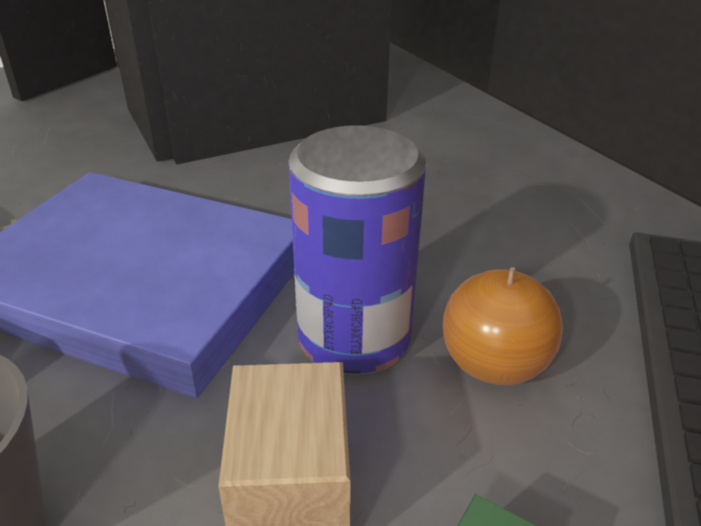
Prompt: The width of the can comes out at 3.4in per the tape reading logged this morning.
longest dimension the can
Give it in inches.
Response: about 7.1in

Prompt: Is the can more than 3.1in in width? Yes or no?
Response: yes

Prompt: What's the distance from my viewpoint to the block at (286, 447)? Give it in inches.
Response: about 14.2in

